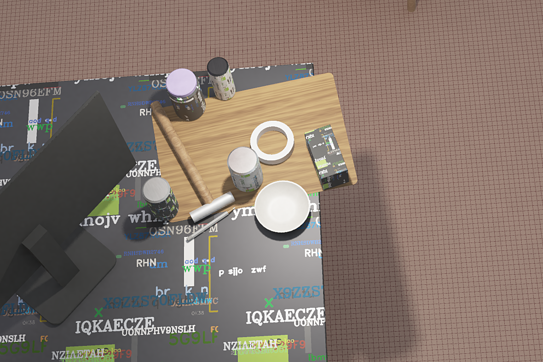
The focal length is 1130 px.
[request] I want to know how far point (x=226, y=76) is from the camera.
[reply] Estimated at 8.9ft.
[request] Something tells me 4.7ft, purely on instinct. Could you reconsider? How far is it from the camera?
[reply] It's 8.9ft away.
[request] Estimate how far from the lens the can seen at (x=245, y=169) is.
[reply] The depth is 8.6ft.
